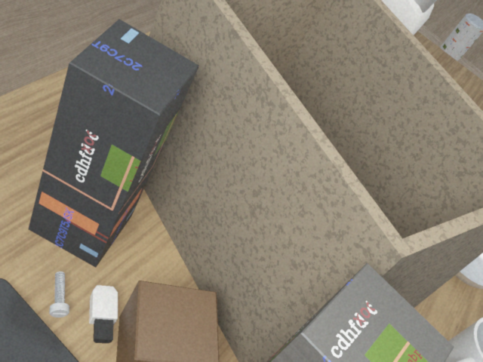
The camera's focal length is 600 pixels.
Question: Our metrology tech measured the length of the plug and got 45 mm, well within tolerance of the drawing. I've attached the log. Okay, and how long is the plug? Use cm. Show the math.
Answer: Real size = 4.5 cm (as stated)
Answer: 4.5 cm
